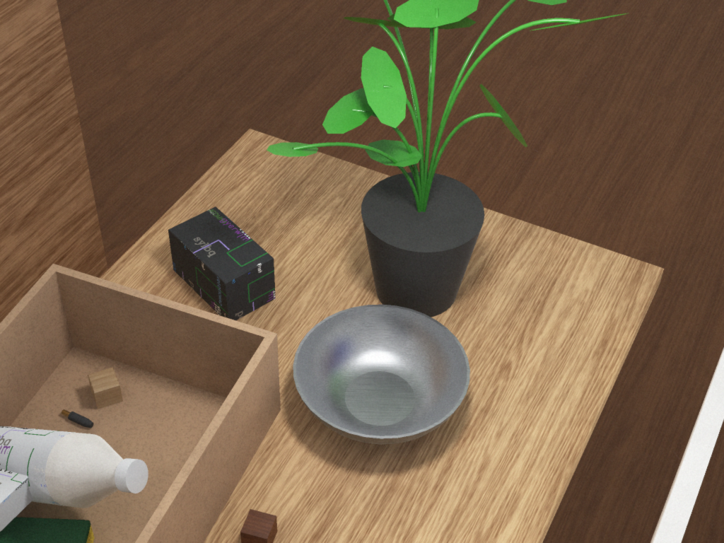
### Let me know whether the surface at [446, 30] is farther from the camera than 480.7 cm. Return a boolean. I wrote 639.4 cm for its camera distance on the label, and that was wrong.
false

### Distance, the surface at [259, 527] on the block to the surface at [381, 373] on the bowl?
24.6 cm

